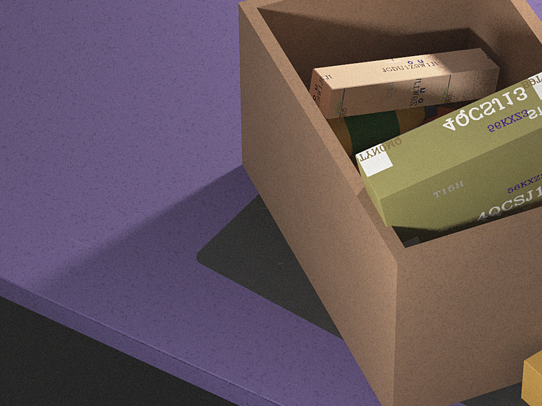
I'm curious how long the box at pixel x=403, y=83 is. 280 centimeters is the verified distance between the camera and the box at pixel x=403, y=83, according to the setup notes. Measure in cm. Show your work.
Distance from the camera = 280.0 cm, as given
Opposite edges: (310, 95), (498, 71)
Size in the image = sqrt((498 - 310)**2 + (95 - 71)**2) = 190 px
Focal length ~ 2890 px
Physical size = distance from the camera * size in the image / focal length = 280.0 * 190 / 2890 = 18.4 cm
